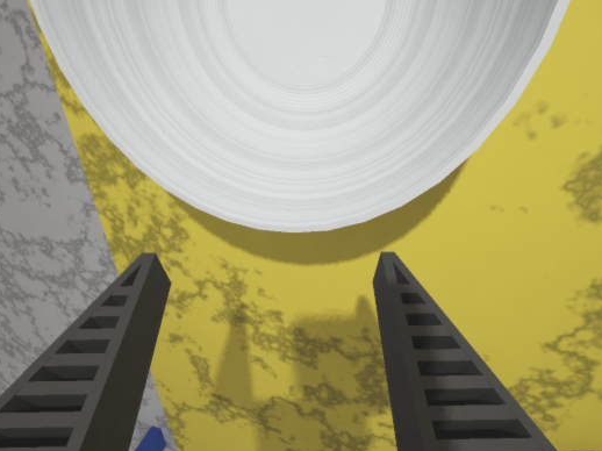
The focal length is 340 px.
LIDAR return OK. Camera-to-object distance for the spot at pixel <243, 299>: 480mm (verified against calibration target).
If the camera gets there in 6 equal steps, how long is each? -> It works out to 80mm.
